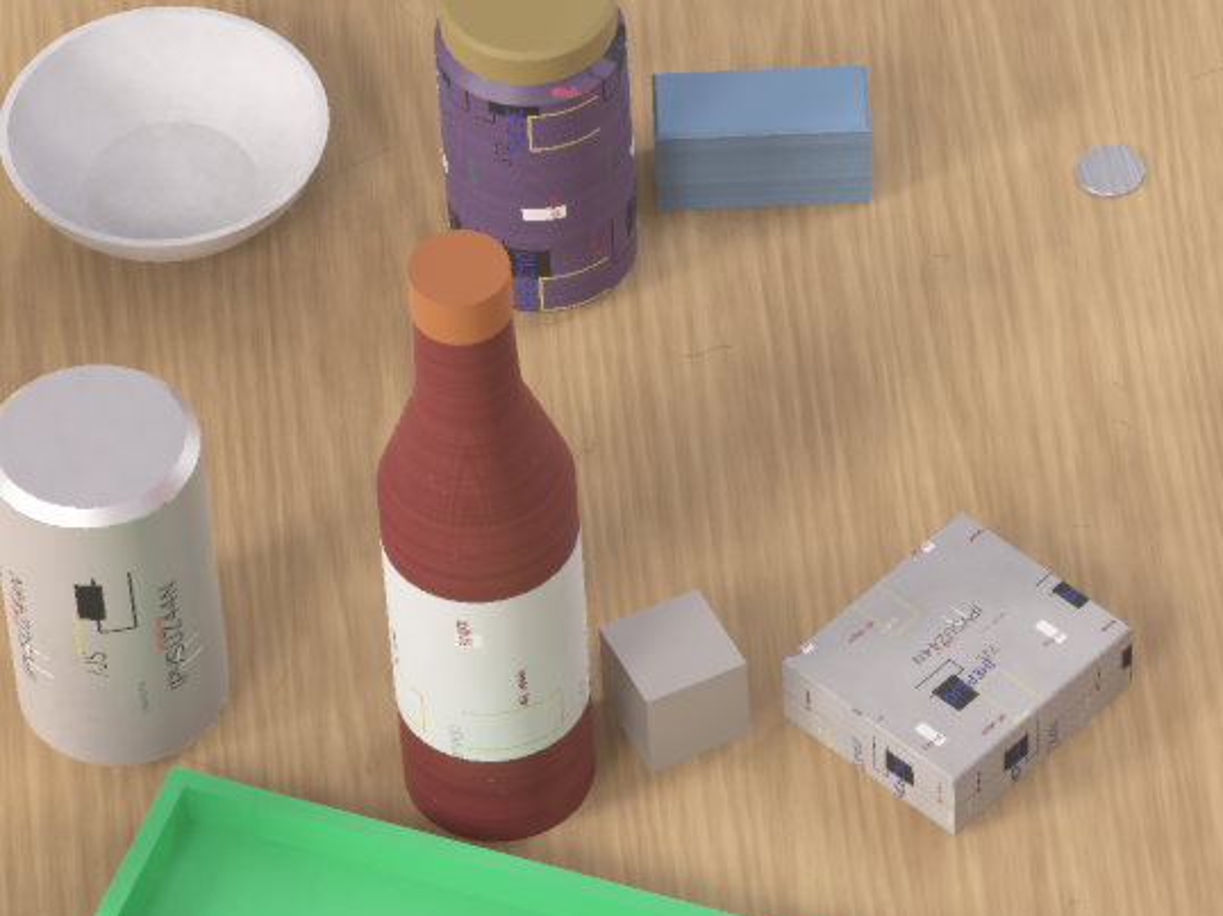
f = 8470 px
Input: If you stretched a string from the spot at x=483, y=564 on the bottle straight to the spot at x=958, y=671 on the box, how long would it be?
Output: 0.18 m.
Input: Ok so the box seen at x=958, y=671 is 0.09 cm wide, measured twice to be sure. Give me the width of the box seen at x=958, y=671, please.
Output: About 0.09 m, going by the photo. Is 0.09 cm a typo?
